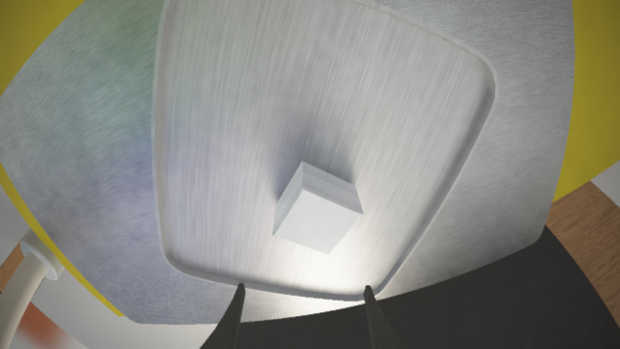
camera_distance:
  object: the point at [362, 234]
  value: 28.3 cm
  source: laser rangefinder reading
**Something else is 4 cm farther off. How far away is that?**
32.3 cm

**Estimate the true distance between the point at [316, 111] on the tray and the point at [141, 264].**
31.6 cm

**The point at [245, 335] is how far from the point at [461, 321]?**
65.6 cm

